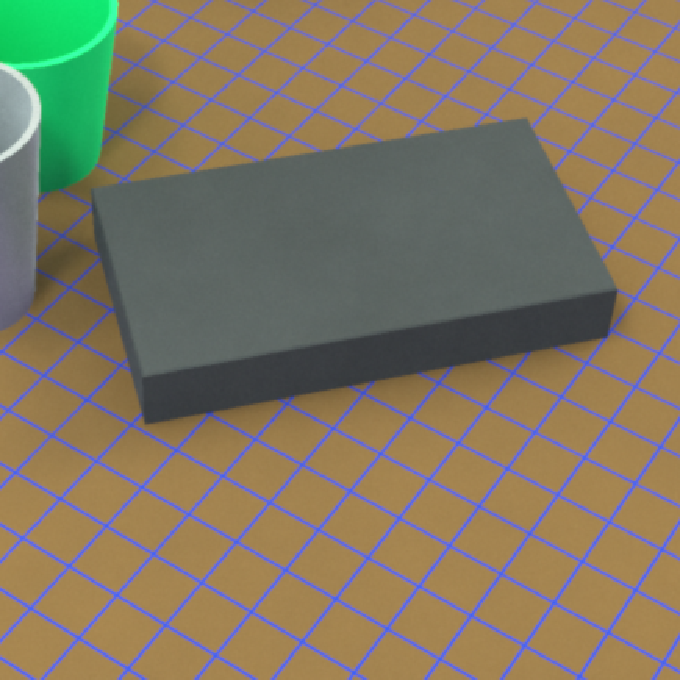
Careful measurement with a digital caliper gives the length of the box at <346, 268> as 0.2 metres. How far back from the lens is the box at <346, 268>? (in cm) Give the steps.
Physical span = 20.0 cm (your figure)
Edge pixels: (112, 307), (581, 219)
Span in the image = sqrt((581 - 112)^2 + (307 - 219)^2) = 477 px
Focal length: about 1790 px
Distance from the camera = focal length * physical span / span in the image = 1790 * 20.0 / 477 = 75.1 cm
